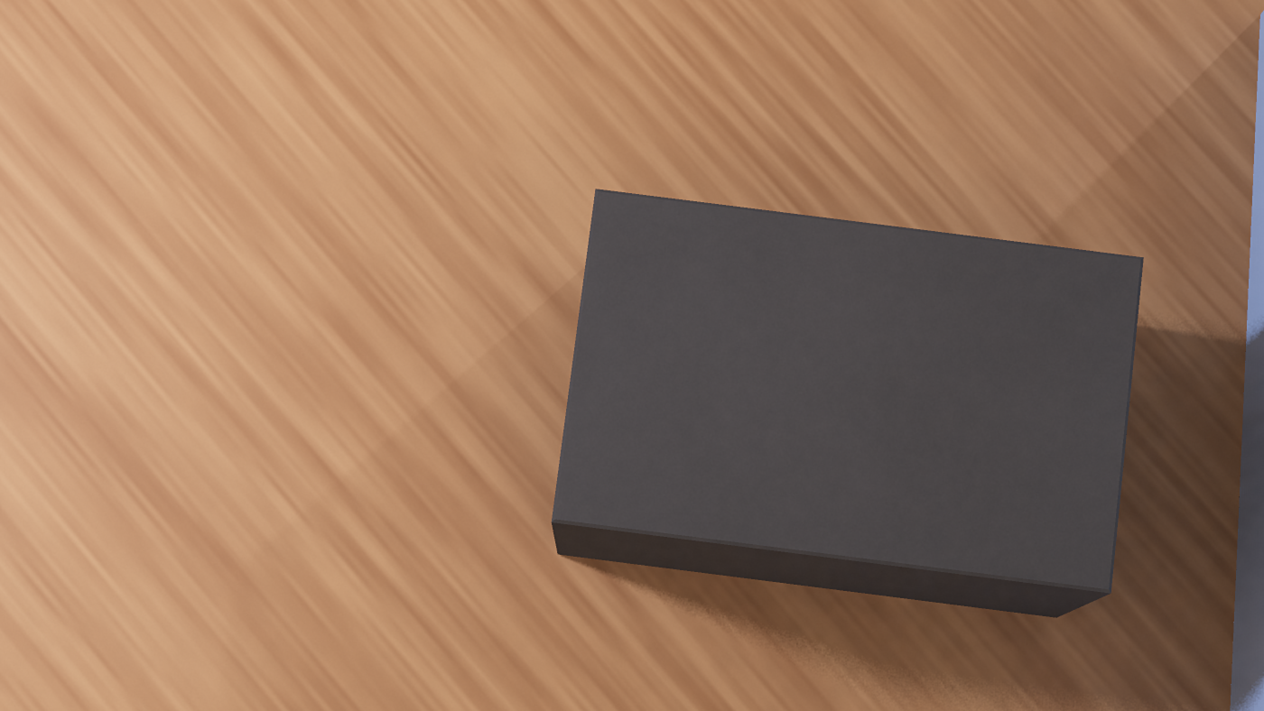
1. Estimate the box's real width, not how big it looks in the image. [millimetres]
136 mm
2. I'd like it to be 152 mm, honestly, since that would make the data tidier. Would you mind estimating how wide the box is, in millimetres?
136 mm
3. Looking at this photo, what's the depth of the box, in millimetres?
671 mm
